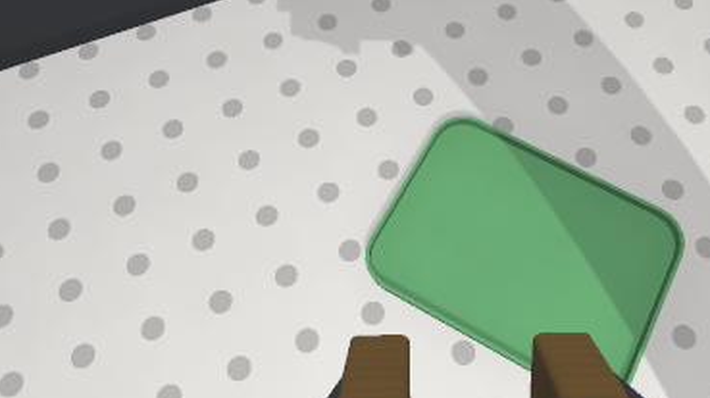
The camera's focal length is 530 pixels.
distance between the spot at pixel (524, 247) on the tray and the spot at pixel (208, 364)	9.5 in
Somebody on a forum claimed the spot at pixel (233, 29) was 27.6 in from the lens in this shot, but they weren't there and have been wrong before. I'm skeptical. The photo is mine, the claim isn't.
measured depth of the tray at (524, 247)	15.2 in
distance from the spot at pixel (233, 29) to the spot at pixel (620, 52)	13.2 in
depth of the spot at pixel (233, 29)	19 in
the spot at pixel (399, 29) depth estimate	18.2 in
